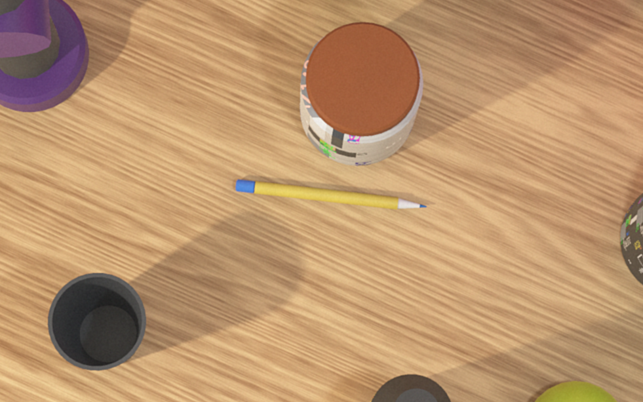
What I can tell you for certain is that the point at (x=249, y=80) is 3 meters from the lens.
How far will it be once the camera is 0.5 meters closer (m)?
2.5 meters

